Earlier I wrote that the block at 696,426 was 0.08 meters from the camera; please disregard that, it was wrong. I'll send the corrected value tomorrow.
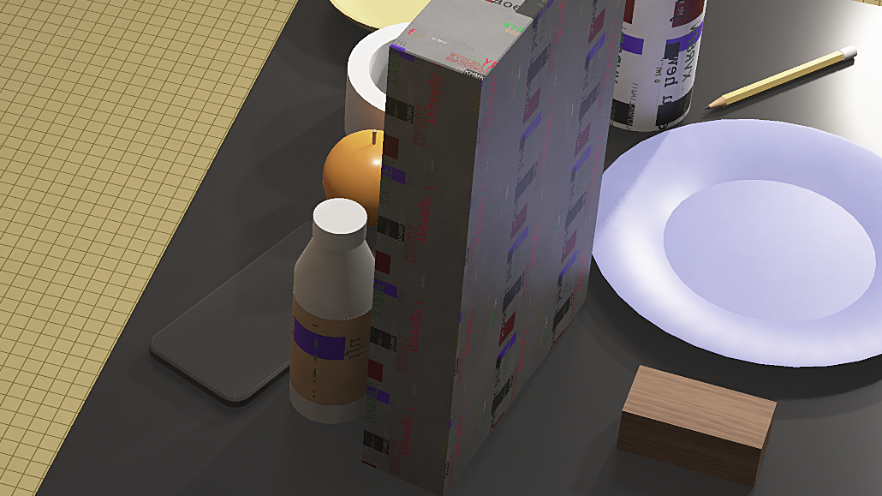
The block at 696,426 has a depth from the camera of 1.57 meters.
